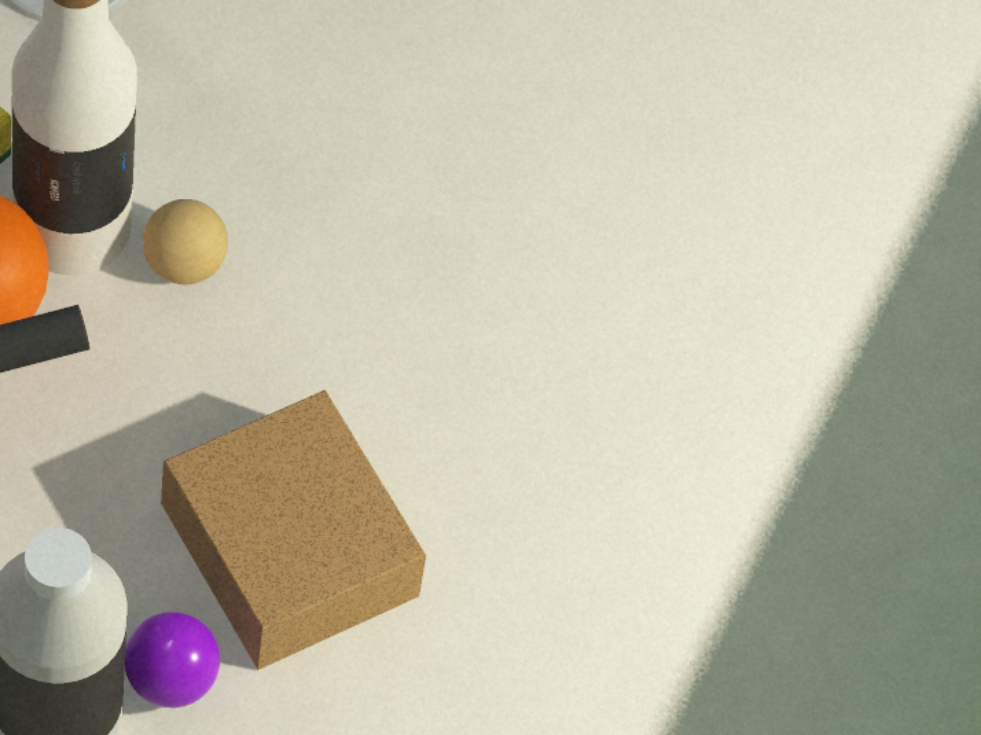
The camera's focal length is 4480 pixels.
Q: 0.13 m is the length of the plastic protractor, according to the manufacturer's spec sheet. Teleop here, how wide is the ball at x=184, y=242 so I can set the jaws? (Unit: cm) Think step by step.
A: Distance from the camera ~ 222.3 cm
Endpoints: (143, 241), (227, 241)
Size in the image = 227 - 143 = 84 px
Physical size = distance from the camera * size in the image / focal length = 222.3 * 84 / 4480 = 4.2 cm
